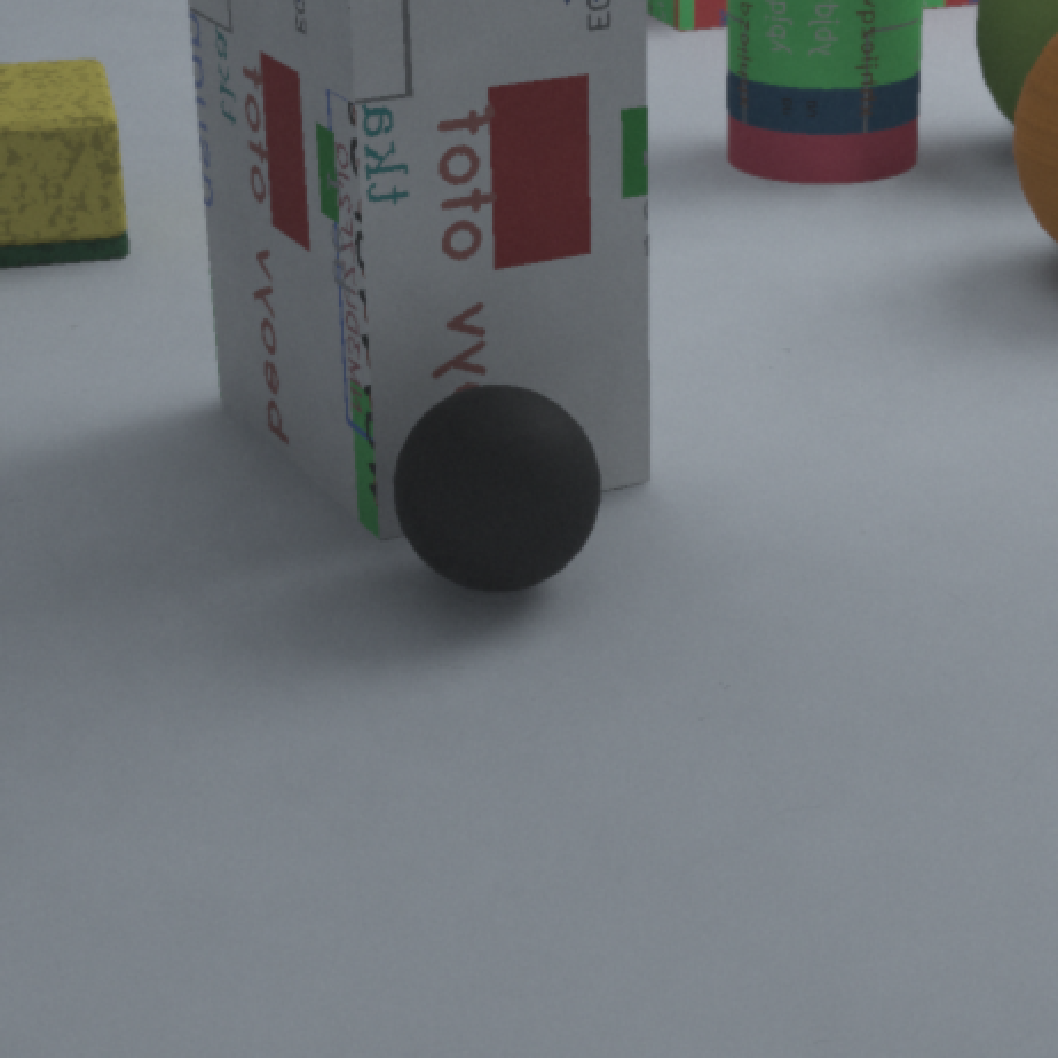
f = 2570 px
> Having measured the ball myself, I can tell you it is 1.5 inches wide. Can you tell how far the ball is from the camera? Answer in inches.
18.3 inches.
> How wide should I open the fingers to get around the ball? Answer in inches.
1.5 inches.
